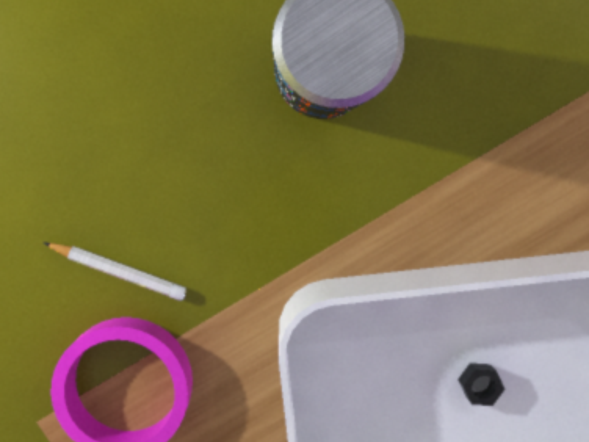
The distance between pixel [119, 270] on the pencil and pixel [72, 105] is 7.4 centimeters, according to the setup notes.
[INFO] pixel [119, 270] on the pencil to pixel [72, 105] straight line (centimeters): 7.4
